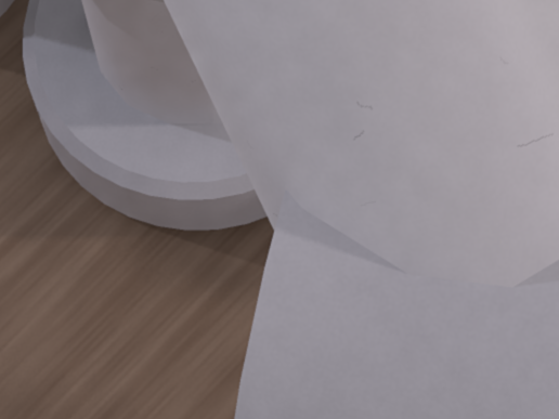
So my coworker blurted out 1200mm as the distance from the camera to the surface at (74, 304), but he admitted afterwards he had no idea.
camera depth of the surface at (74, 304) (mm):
587
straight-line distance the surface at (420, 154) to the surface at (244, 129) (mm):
30
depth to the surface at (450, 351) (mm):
294
